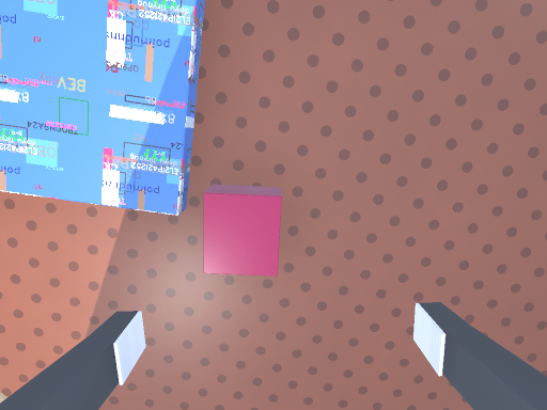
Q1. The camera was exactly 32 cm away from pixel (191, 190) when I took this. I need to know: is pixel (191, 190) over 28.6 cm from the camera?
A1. Yes.

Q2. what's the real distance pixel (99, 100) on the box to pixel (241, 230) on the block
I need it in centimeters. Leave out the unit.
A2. 15.9

